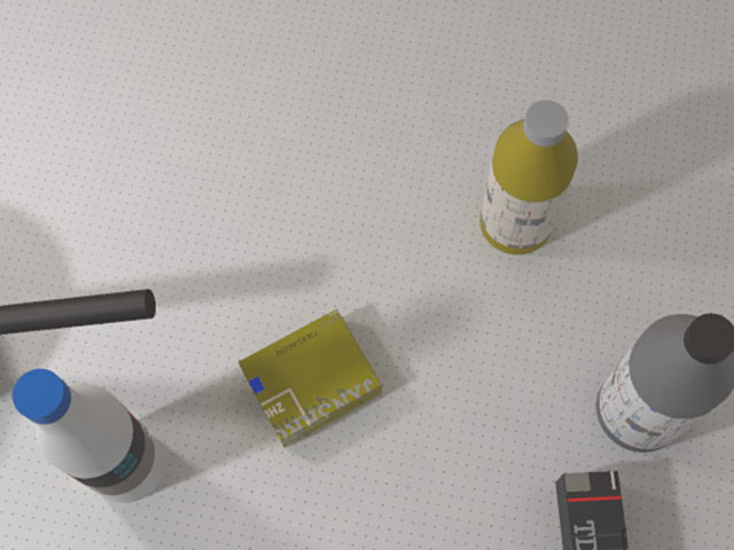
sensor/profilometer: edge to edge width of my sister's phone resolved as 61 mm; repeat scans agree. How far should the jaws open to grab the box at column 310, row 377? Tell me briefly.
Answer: That'd be about 89 mm.
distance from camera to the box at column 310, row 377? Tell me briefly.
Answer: 822 mm or so.
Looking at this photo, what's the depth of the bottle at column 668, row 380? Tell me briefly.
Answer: Roughly 687 mm from the viewpoint.
